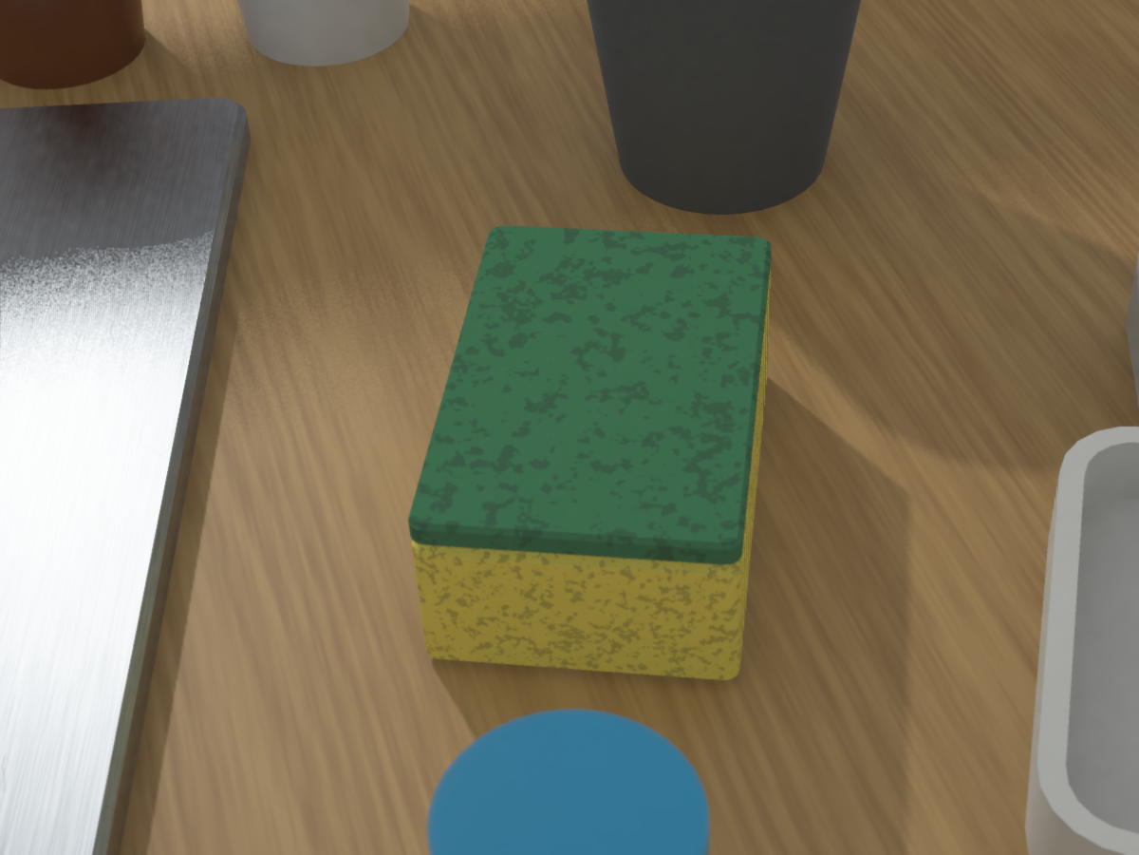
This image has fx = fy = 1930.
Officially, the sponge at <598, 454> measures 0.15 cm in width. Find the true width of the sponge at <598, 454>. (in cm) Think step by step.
0.15 cm can't be right, so I'll go by the picture.
Distance ~ 38.9 cm
Endpoints: (432, 435), (758, 459)
Apparent span = sqrt((758 - 432)**2 + (459 - 435)**2) = 327 px
True span = distance * apparent span / focal length = 38.9 * 327 / 1930 = 6.6 cm
